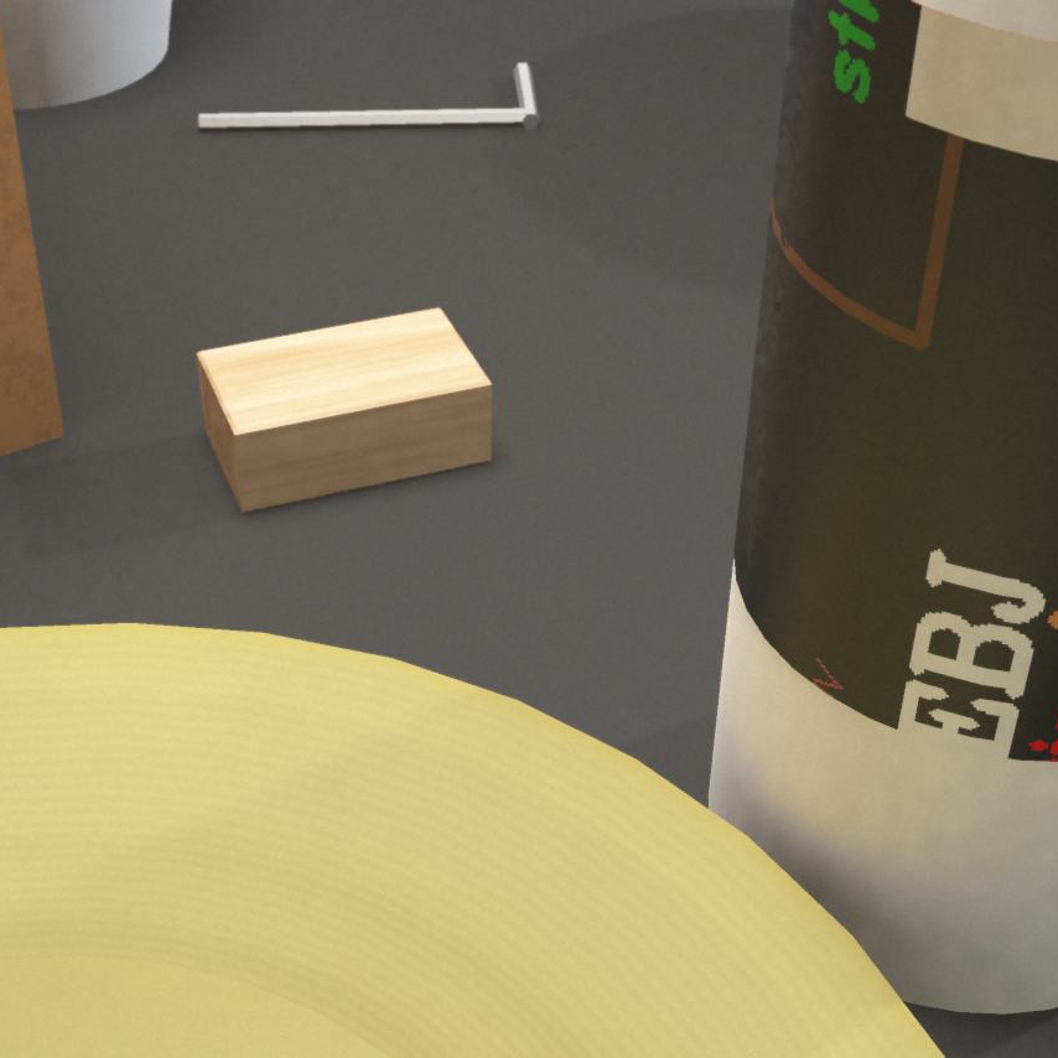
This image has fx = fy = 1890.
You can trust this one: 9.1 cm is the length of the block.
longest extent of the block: 9.1 cm
